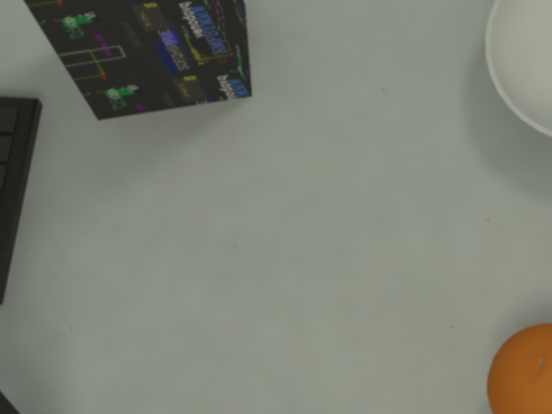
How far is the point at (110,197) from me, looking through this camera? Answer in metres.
1.75 metres
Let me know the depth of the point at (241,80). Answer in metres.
1.73 metres
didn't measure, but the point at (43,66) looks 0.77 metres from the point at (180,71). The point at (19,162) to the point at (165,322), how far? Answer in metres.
0.14 metres
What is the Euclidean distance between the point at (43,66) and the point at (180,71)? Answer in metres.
0.11 metres
